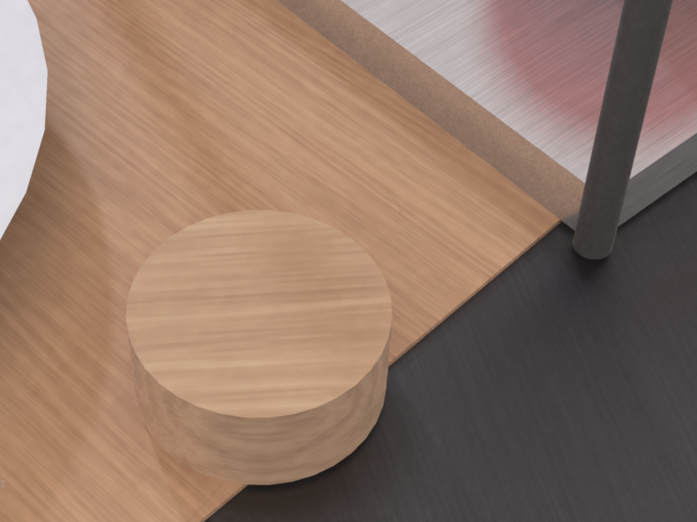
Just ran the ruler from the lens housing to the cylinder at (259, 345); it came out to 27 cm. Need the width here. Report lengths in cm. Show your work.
Depth = 27.0 cm (as stated)
Edges: (129, 347), (389, 347)
Span in the image = 389 − 129 = 260 px
Focal length ≈ 1580 px
True span = depth × span in the image ÷ focal length = 27.0 × 260 ÷ 1580 = 4.4 cm
